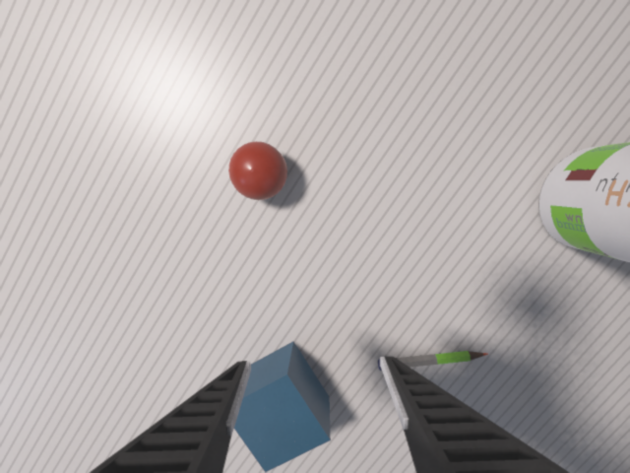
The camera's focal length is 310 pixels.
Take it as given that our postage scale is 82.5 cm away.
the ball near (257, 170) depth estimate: 19.7 cm
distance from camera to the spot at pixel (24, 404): 27.6 cm
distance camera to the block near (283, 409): 21.8 cm
